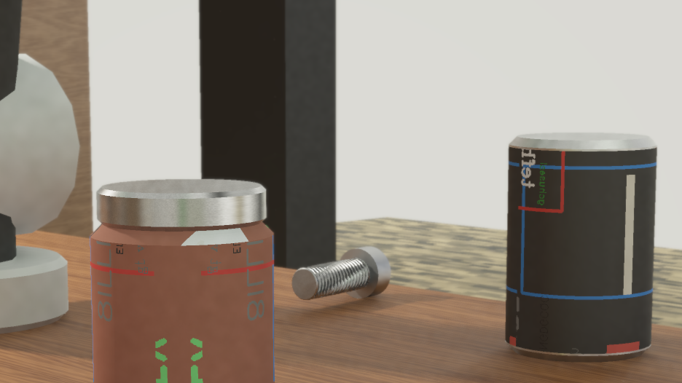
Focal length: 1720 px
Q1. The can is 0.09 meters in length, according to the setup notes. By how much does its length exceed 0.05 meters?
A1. It works out to 0.04 meters.

